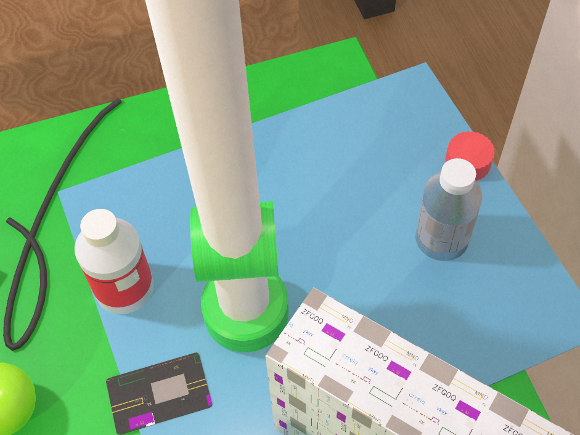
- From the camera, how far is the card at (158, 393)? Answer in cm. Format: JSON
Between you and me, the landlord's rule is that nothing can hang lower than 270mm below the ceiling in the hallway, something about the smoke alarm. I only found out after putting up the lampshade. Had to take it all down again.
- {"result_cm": 77.8}
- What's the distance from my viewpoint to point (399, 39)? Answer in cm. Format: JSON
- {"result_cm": 222.9}
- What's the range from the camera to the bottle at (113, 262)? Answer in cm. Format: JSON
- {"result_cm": 74.6}
